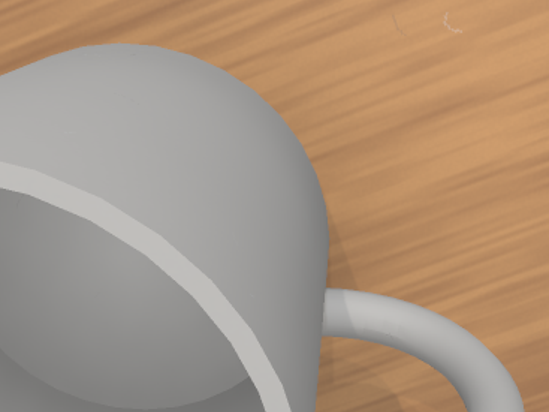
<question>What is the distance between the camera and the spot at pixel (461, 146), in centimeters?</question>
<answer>Roughly 20.3 cm</answer>
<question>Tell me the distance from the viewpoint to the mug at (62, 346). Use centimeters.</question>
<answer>Roughly 22 cm</answer>
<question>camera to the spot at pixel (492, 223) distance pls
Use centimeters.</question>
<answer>Roughly 20.7 cm</answer>
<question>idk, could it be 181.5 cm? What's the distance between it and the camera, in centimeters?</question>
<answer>Roughly 20.7 cm</answer>
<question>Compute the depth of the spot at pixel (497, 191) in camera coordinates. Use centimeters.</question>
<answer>Roughly 20.5 cm</answer>
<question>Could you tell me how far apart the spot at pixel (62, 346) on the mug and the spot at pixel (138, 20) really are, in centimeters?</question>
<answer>Roughly 7.8 cm</answer>
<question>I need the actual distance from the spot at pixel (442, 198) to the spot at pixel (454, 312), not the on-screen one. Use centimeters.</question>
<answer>Roughly 2.8 cm</answer>
